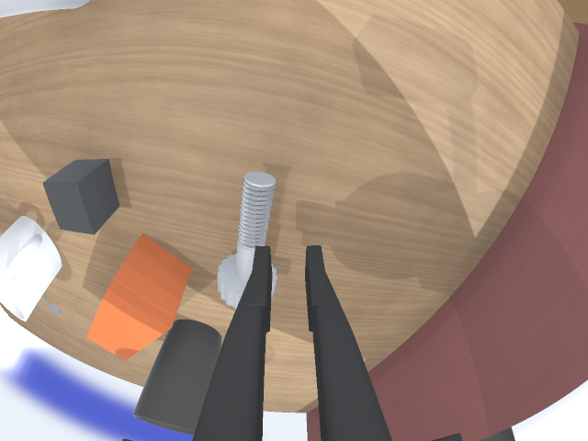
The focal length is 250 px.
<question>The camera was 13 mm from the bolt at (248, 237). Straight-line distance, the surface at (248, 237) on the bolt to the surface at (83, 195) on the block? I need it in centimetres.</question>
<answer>~10 centimeters.</answer>
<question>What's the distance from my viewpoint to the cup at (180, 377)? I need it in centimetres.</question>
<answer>~16 centimeters.</answer>
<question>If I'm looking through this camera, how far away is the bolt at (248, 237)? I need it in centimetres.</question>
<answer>13 mm can't be right. It looks like about 13 centimeters.</answer>
